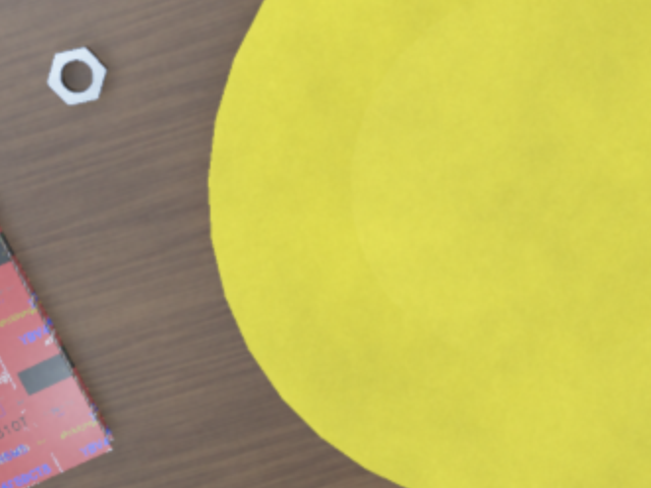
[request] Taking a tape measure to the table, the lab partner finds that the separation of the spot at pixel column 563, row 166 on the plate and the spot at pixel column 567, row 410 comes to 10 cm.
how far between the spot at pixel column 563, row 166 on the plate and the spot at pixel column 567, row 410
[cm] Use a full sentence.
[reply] The Euclidean distance from the spot at pixel column 563, row 166 on the plate to the spot at pixel column 567, row 410 measures 10 cm.
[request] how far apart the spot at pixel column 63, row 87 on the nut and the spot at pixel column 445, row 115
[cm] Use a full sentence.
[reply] A string stretched from the spot at pixel column 63, row 87 on the nut to the spot at pixel column 445, row 115 would measure 15 cm.
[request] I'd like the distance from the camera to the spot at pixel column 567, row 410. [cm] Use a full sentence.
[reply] The distance between the lens and the spot at pixel column 567, row 410 is 42 cm.
